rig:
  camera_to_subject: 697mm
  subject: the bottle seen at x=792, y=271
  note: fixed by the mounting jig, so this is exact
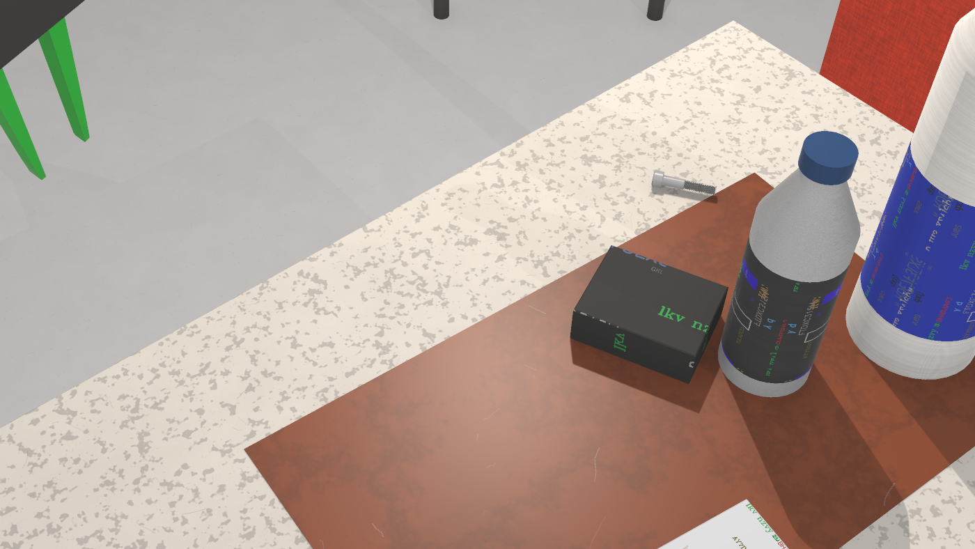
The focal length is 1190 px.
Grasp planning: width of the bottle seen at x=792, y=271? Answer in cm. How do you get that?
Distance = 69.7 cm, as given
Opposite edges: (745, 245), (842, 280)
Apparent size = √((842 − 745)² + (280 − 245)²) = 103 px
Actual size = distance × apparent size / focal length = 69.7 × 103 / 1190 = 6.0 cm
